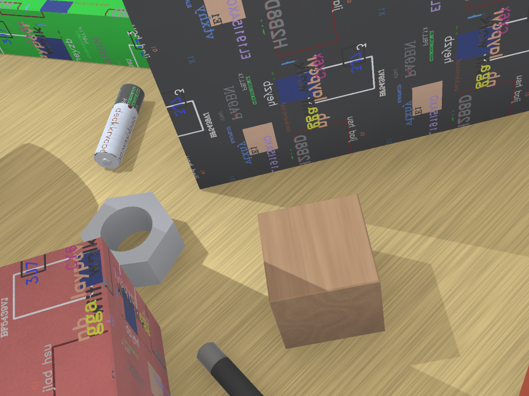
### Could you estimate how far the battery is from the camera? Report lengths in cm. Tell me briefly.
About 36.9 cm.

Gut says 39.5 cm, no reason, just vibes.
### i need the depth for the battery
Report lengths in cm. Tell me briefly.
36.9 cm or so.

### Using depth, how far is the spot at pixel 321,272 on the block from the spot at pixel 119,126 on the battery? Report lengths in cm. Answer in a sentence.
My estimate is 15.9 cm.

